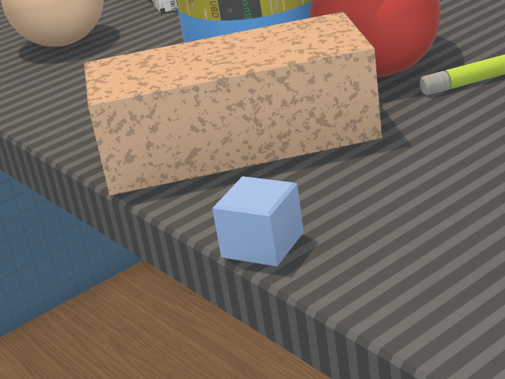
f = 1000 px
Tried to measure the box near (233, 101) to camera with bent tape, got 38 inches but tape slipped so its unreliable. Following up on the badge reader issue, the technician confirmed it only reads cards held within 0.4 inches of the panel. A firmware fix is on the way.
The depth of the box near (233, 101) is 18.3 inches.
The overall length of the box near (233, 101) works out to 5.3 inches.
